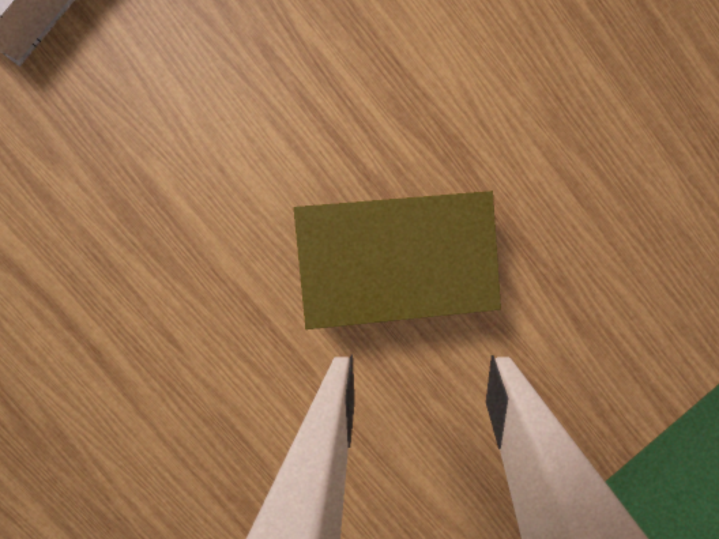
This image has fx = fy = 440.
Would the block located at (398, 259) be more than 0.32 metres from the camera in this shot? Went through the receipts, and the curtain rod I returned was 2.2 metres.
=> No
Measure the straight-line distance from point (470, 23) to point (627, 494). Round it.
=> 1.16 metres
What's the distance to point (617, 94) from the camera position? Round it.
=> 0.24 metres
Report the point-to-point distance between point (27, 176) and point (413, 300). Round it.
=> 0.21 metres
